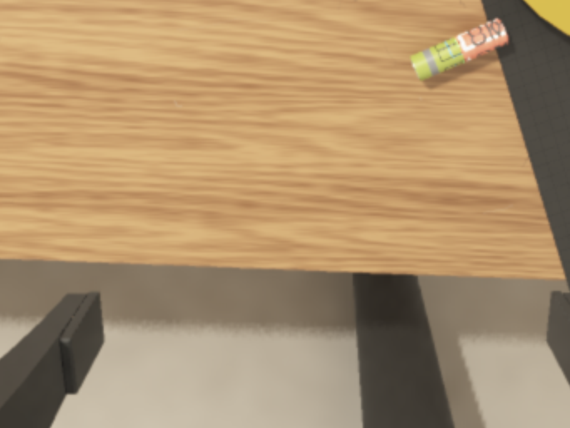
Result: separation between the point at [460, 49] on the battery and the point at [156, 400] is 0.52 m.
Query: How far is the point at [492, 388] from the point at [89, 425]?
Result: roughly 0.386 m
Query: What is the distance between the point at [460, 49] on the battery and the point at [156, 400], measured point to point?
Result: 0.52 m
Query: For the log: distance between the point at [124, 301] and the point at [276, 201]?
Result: roughly 0.575 m
